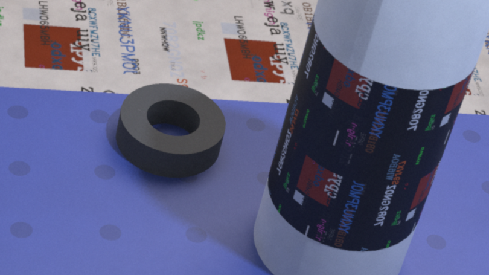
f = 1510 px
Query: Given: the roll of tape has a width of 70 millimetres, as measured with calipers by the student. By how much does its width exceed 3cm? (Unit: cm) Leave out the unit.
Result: 4
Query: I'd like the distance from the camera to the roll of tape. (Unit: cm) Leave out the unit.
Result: 99.1
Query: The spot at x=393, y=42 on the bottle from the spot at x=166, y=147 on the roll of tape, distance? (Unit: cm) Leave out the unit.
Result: 23
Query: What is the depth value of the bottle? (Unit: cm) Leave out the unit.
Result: 83.1
